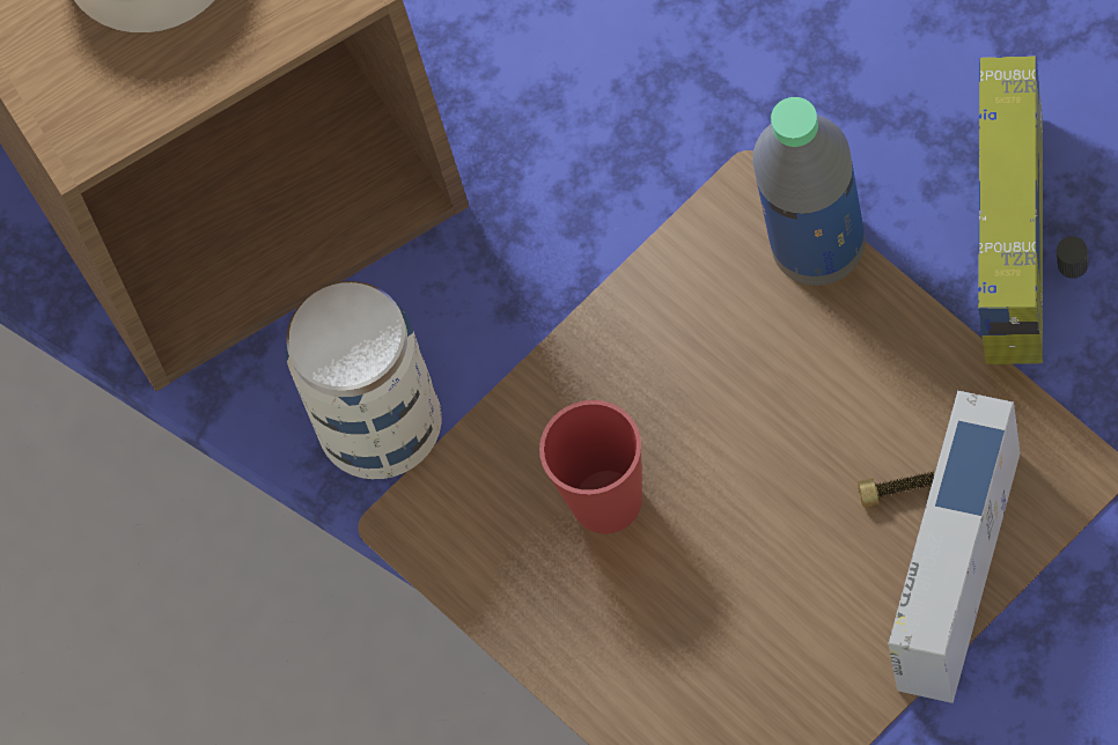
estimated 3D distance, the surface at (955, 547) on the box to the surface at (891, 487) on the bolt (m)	0.12
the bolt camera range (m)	3.7
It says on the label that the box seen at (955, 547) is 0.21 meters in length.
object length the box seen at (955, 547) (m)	0.21
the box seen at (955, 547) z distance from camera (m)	3.73
